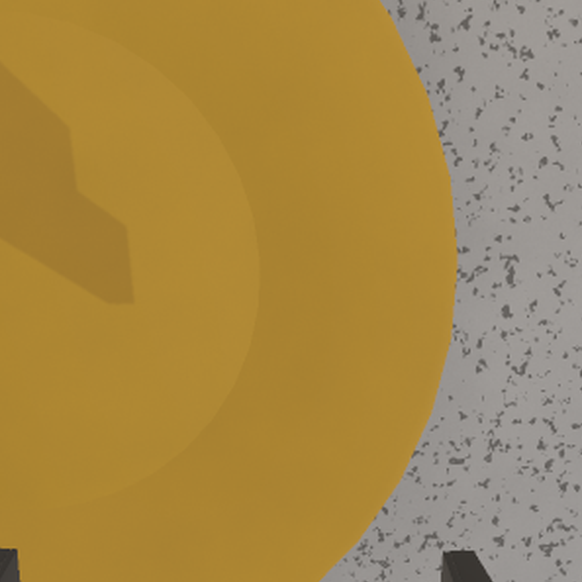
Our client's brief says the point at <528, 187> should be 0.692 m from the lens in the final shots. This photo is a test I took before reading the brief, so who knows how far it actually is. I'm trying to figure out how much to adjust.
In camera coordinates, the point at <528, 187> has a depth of 0.241 m.
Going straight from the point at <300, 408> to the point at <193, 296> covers 0.044 m.
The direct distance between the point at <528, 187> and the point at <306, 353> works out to 0.078 m.
